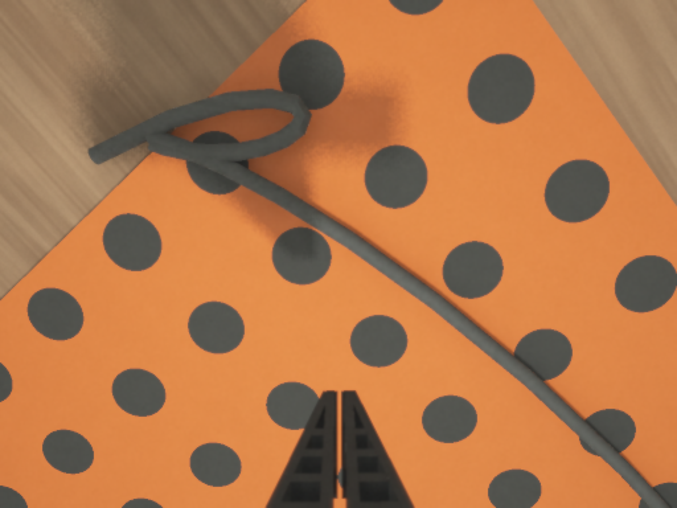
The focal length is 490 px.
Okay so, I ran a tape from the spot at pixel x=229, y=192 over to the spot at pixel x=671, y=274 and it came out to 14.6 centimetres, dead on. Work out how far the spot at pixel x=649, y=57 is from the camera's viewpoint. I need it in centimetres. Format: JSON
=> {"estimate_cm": 14.3}
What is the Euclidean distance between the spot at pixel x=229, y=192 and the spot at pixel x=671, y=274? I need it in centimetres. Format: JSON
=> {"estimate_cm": 14.6}
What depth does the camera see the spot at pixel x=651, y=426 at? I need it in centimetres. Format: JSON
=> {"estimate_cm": 17.4}
